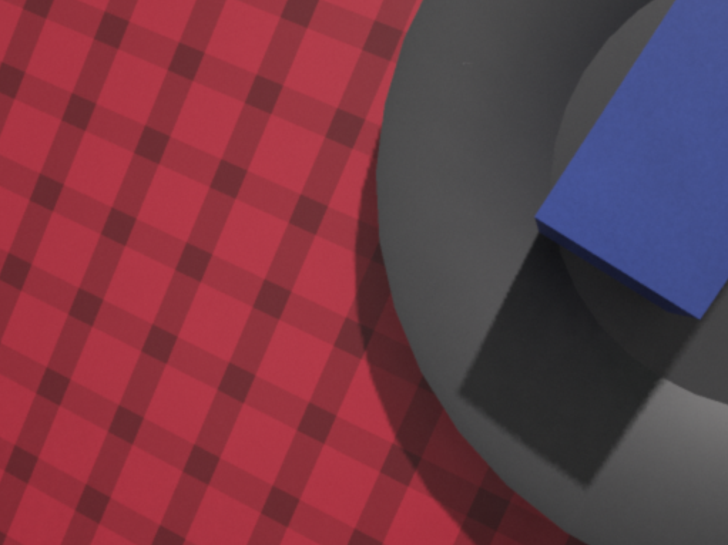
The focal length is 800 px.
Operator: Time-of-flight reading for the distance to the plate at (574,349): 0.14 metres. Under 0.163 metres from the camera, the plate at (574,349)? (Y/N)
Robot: Y.
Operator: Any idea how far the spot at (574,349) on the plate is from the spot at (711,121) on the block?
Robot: Straight line: 0.048 metres.
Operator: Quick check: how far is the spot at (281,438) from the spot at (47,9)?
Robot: 0.104 metres
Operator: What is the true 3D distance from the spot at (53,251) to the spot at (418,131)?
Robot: I get 0.084 metres.
